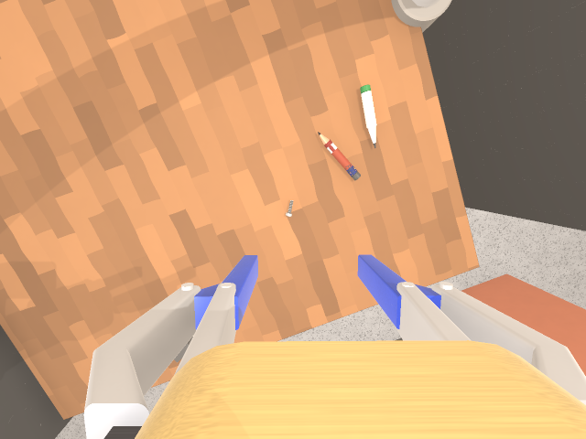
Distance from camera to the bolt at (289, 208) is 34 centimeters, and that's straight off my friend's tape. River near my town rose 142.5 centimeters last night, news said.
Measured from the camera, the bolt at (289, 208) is 34 centimeters away.
